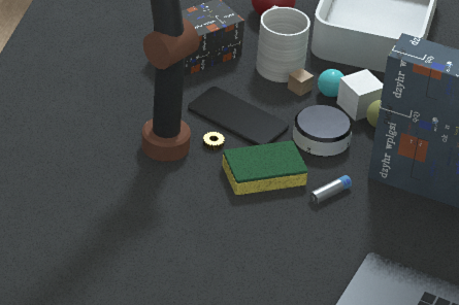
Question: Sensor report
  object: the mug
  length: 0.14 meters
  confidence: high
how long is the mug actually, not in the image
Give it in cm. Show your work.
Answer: Real span ≈ 14.0 cm, as given
No estimate is needed, so the answer is 14.0 cm.
